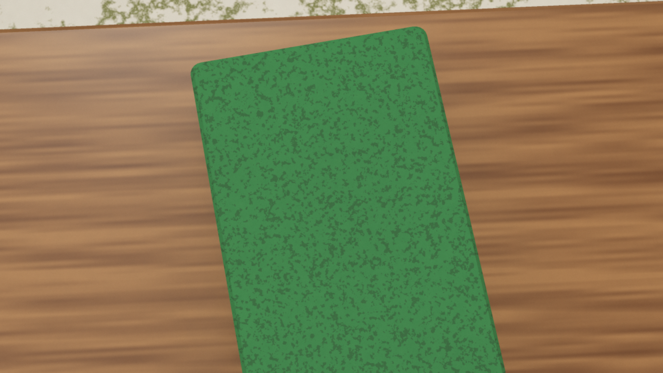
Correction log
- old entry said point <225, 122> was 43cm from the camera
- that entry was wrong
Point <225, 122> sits 33.6cm from the camera.
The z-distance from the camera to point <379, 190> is 33.1cm.
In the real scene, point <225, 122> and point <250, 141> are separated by 0.8cm, point to point.
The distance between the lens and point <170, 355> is 34.2cm.
